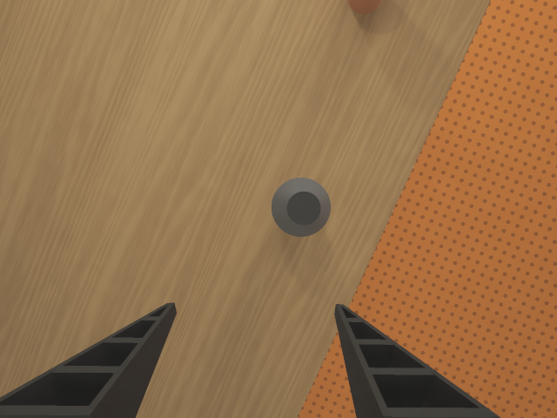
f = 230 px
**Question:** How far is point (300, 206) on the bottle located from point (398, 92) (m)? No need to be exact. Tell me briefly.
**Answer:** Just about 0.28 metres.

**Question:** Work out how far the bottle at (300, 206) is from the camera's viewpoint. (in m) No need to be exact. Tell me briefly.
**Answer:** Estimated at 0.2 metres.

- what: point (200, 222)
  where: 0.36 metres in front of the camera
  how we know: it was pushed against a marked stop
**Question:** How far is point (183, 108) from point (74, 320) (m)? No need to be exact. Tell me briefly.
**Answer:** 0.39 metres

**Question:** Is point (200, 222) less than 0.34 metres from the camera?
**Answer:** Nope

